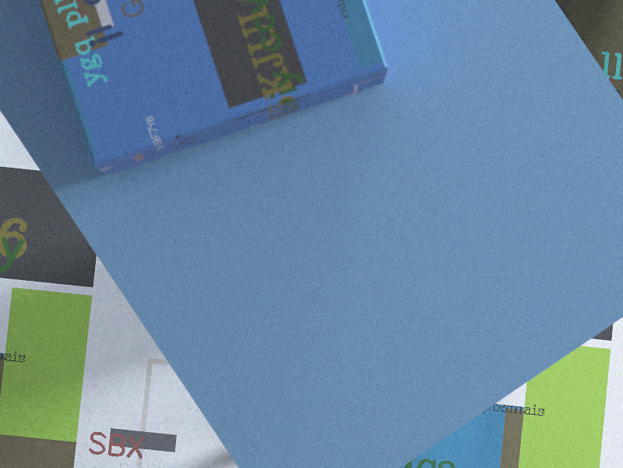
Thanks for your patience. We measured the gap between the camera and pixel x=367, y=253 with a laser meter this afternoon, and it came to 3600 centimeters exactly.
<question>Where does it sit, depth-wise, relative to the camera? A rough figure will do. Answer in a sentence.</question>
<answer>About 58 centimeters, going by the photo. Is 3600 centimeters a typo?</answer>
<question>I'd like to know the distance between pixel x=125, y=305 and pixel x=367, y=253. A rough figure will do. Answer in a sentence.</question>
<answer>It comes to 62 centimeters.</answer>
